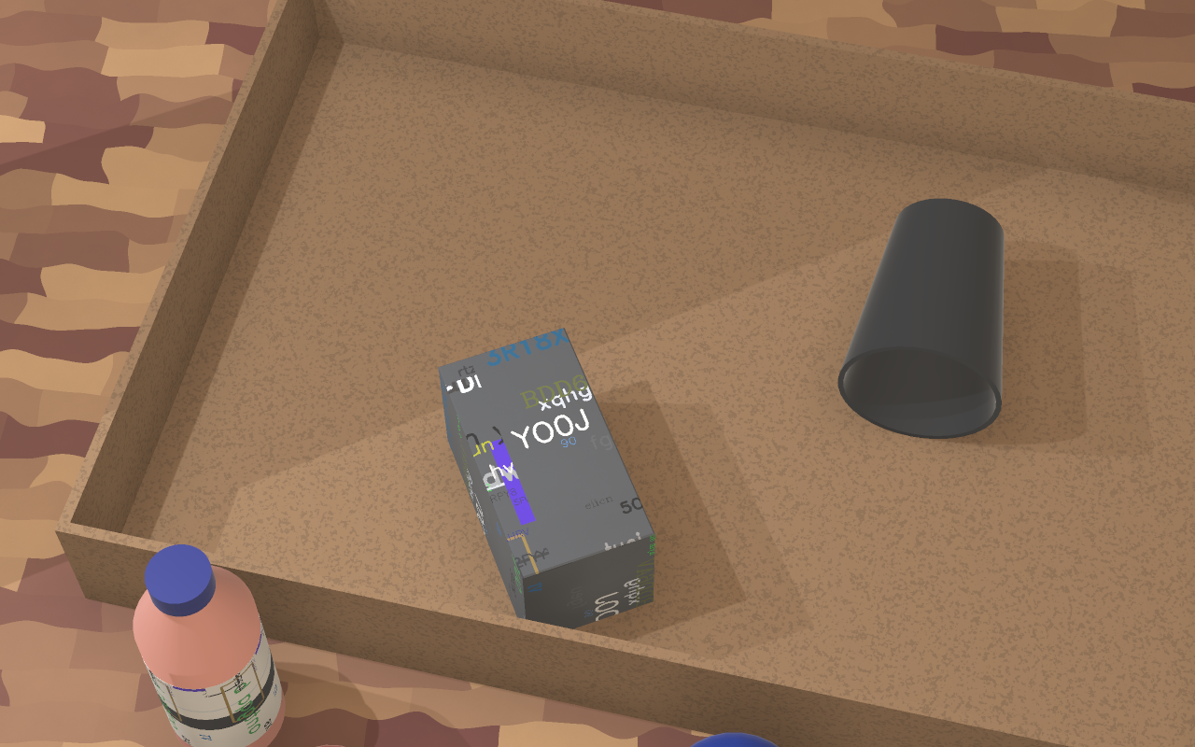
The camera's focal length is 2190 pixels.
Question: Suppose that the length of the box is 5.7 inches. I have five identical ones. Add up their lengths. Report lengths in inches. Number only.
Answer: 28.5

